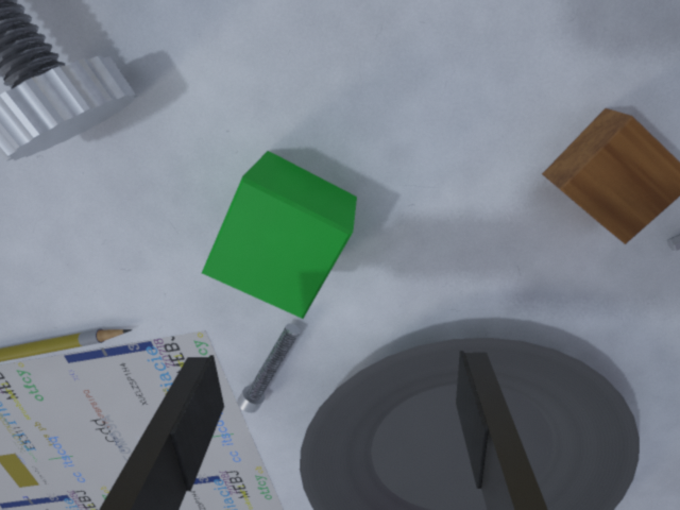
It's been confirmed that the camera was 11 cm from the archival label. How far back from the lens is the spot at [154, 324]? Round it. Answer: 23 cm.
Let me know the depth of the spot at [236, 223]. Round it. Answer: 16 cm.
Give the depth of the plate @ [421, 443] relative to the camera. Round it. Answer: 25 cm.
